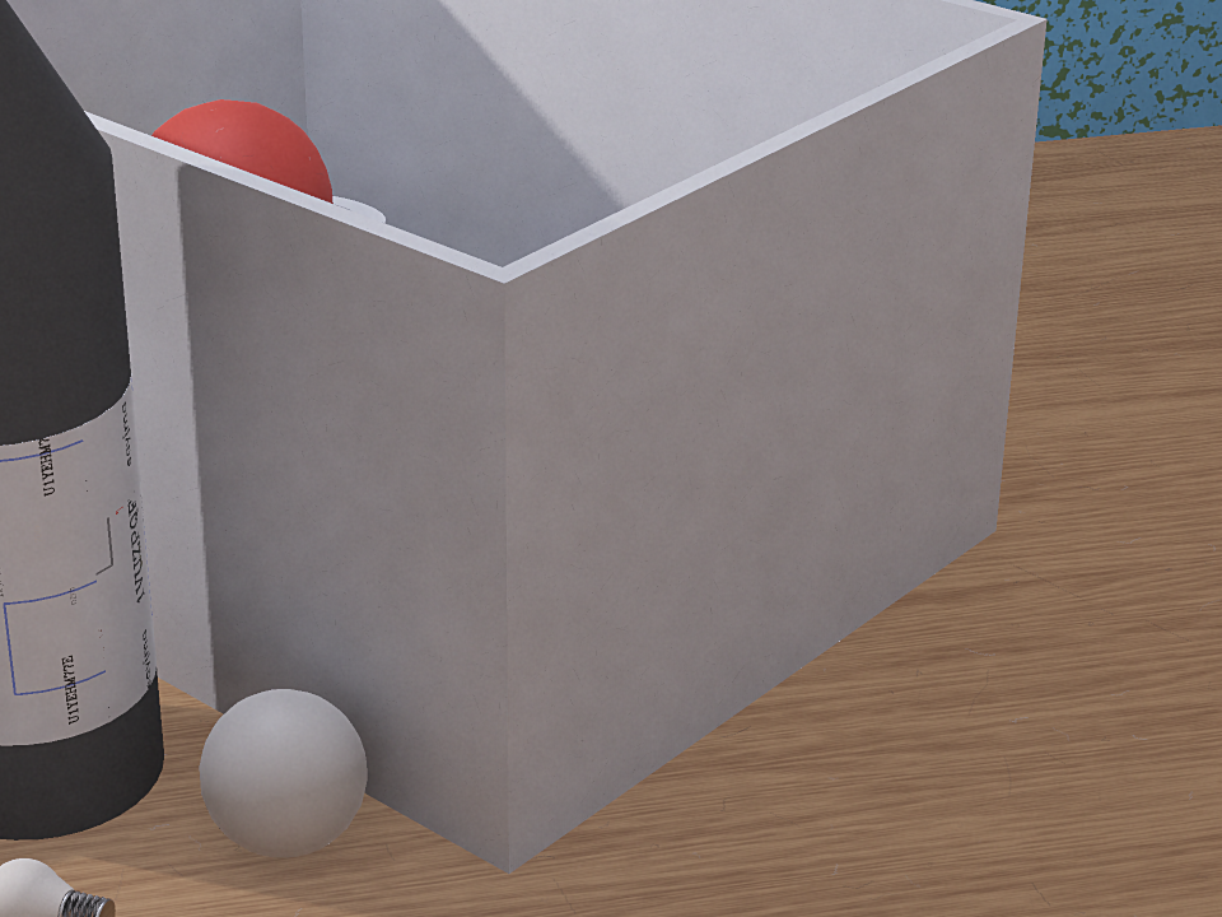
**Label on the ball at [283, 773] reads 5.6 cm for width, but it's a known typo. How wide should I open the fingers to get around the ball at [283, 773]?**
About 5.5 cm across.

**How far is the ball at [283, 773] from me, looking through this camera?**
The ball at [283, 773] sits about 85.1 cm away.

